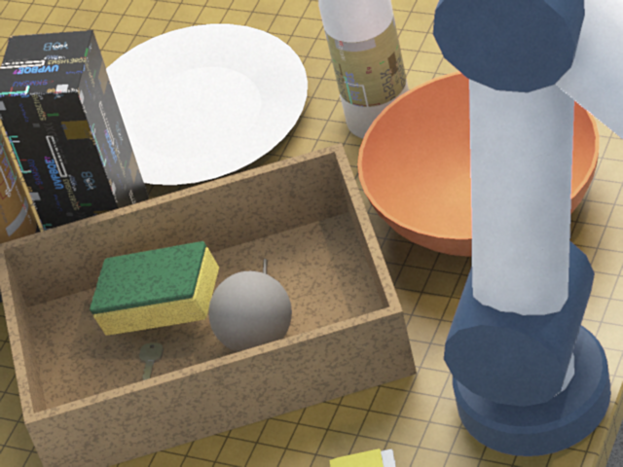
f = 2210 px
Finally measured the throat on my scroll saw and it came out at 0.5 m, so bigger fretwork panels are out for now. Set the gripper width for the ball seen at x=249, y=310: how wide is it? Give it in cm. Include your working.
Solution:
Distance: about 175.2 cm
Edges: (209, 321), (288, 297)
Size in pixels = sqrt((288 - 209)^2 + (321 - 297)^2) = 83 px
Physical size = distance * size in pixels / focal length = 175.2 * 83 / 2210 = 6.6 cm
